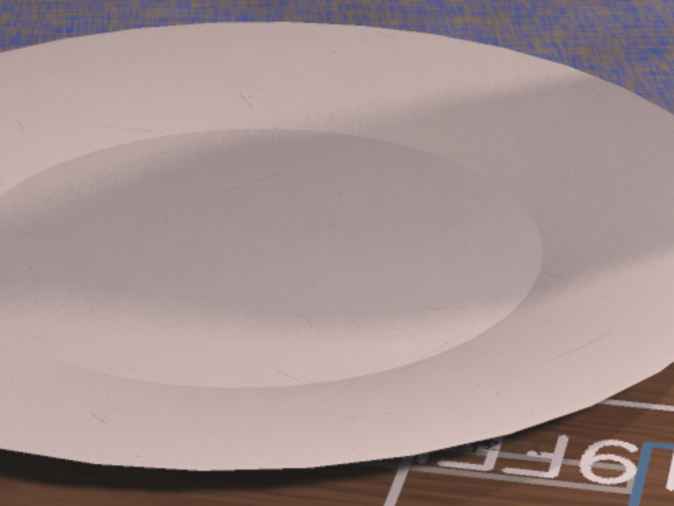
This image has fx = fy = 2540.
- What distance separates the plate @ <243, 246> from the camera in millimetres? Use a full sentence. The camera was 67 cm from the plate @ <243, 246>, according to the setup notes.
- The camera is separated from the plate @ <243, 246> by 670 mm.
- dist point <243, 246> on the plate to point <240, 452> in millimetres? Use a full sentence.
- Measured point to point, point <243, 246> on the plate and point <240, 452> are 123 mm apart.
